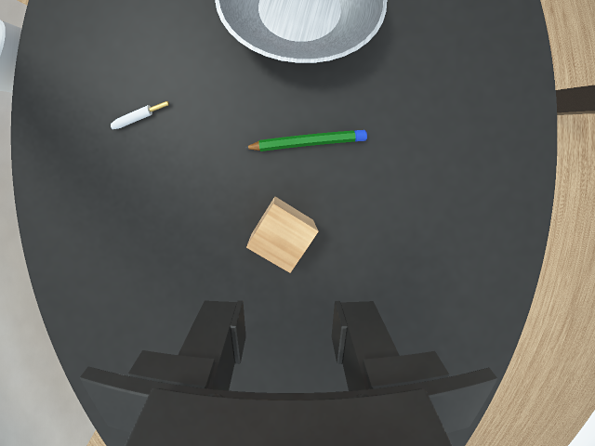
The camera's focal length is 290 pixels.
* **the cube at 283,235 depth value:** 20.5 cm
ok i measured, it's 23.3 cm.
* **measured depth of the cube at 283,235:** 23.3 cm
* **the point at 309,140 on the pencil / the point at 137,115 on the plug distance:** 16.6 cm
